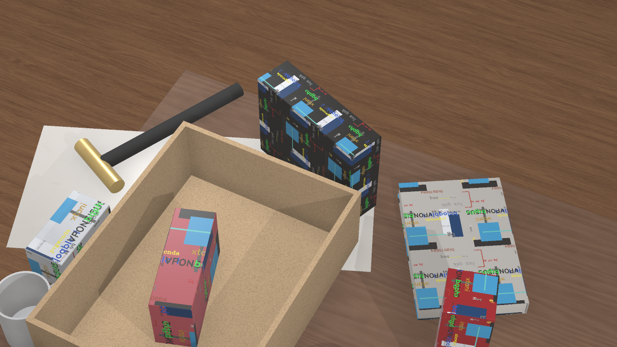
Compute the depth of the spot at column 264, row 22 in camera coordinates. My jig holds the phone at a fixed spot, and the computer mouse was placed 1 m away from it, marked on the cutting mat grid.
Approximately 2.95 m
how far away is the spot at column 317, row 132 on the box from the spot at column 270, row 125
Approximately 0.13 m
